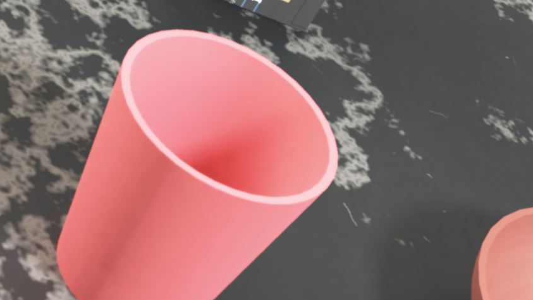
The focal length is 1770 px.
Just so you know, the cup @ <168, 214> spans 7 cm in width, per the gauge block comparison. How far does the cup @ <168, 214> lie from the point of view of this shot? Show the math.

Physical span = 7.0 cm (as stated)
Edge pixels: (106, 108), (254, 259)
Apparent span = √((254 − 106)² + (259 − 108)²) = 211 px
Distance from the camera = focal length × physical span ÷ apparent span = 1770 × 7.0 ÷ 211 = 58.7 cm
